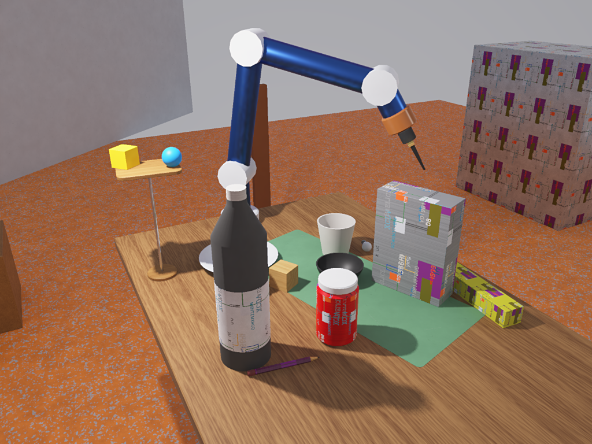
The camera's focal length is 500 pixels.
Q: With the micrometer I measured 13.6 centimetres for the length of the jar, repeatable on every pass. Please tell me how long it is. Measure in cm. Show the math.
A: Physical span = 13.6 cm (your figure)
There's nothing to calculate: the length is 13.6 cm.
